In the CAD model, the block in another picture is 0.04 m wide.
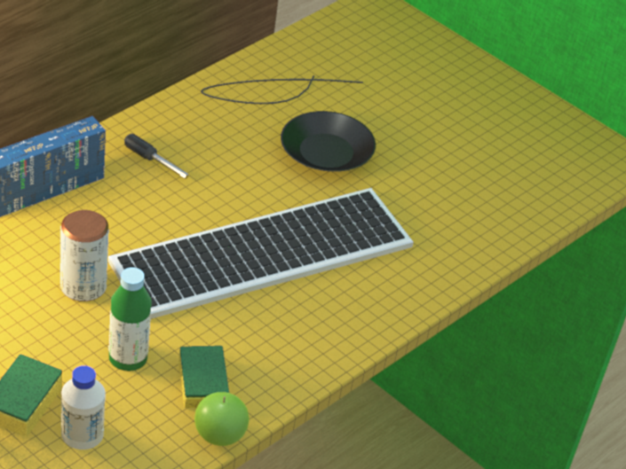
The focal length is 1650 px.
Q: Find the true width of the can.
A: About 0.06 m
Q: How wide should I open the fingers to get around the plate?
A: About 0.15 m
